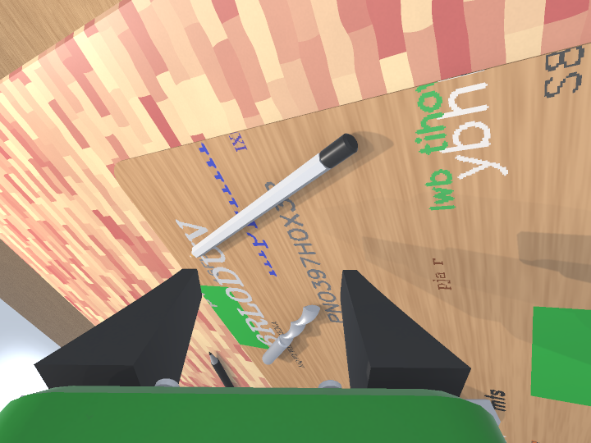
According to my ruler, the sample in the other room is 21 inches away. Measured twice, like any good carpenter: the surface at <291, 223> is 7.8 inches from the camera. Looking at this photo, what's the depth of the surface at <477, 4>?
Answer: roughly 4.1 inches
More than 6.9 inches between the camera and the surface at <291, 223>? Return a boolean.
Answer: true
